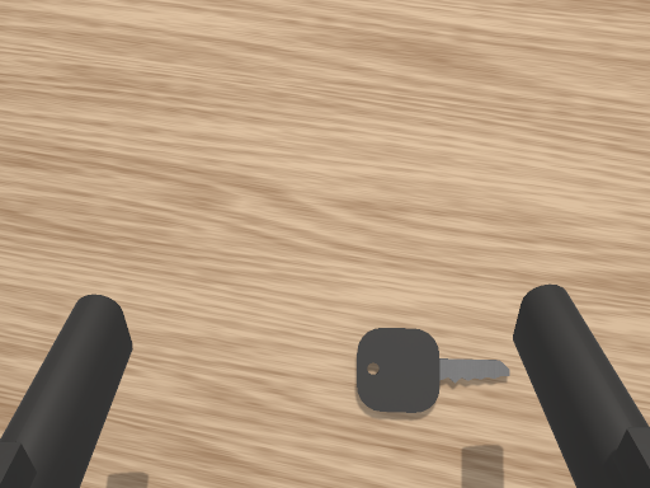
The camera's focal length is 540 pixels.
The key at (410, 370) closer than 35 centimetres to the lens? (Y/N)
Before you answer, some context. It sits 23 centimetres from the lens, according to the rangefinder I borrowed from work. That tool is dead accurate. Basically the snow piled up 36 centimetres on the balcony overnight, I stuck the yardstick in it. Y
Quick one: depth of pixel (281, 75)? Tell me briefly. Relative to the camera, pixel (281, 75) sits at a depth of 26 centimetres.
